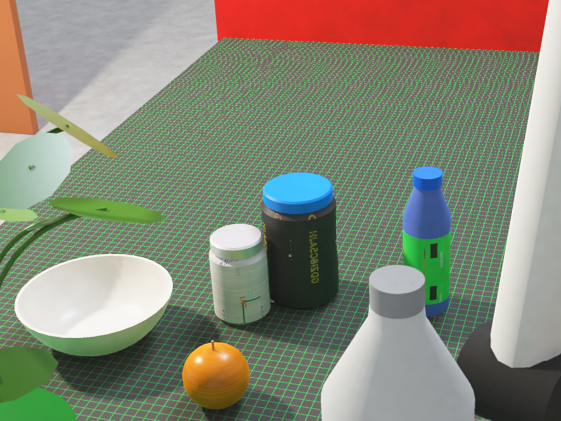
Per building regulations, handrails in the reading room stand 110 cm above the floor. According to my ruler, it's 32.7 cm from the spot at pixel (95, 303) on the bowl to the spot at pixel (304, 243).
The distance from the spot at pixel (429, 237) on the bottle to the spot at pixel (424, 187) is 7 cm.
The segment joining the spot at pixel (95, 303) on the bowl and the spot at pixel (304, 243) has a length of 32.7 cm.
